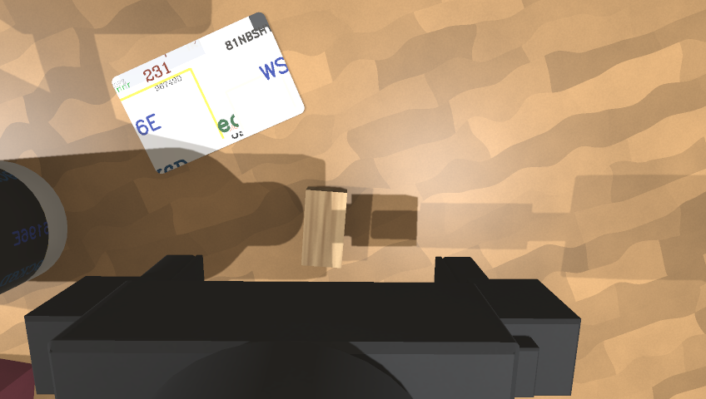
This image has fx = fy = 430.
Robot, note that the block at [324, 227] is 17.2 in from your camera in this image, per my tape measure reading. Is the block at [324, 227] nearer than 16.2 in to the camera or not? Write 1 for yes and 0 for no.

0

